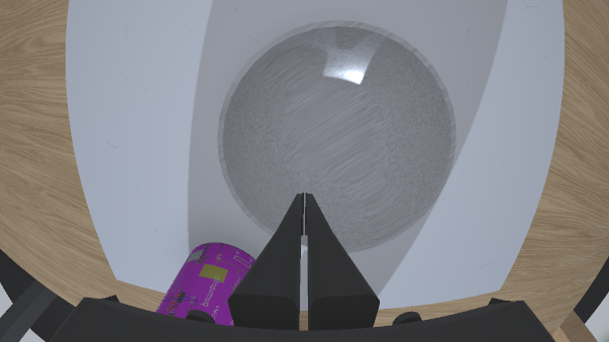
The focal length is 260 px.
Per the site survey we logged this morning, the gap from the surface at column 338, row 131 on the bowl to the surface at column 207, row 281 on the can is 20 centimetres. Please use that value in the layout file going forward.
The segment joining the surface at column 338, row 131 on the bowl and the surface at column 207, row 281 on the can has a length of 20 centimetres.
